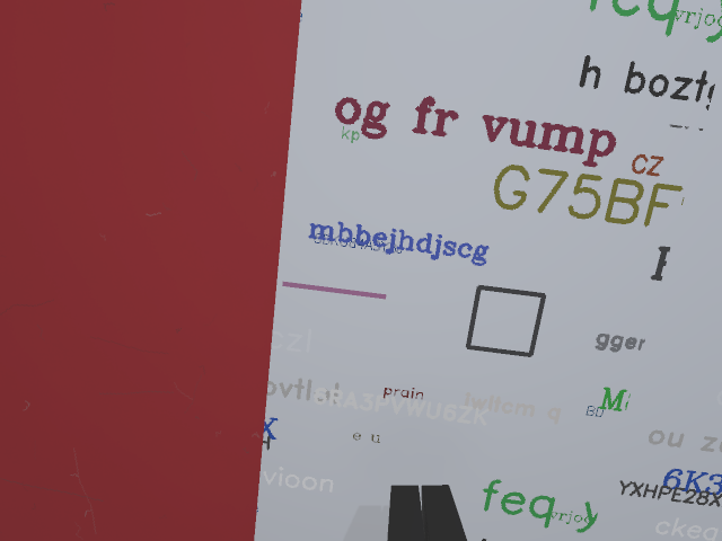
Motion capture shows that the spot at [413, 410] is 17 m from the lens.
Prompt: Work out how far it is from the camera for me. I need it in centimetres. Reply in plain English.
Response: About 17.3 cm, going by the photo. Is 17 m a typo?

